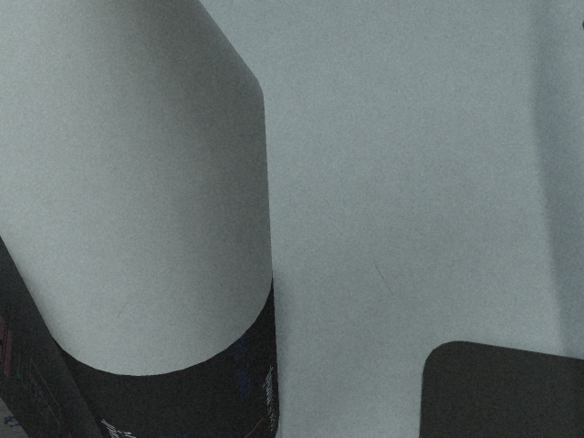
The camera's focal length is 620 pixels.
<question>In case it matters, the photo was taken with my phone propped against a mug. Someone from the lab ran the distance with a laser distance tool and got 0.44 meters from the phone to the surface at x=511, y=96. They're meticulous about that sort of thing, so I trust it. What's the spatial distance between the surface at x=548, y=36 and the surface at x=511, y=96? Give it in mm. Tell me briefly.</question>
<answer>98 millimeters</answer>
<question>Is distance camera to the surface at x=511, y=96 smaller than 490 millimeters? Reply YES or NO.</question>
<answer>YES</answer>
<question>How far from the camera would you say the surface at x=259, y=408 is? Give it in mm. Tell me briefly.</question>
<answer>200 millimeters.</answer>
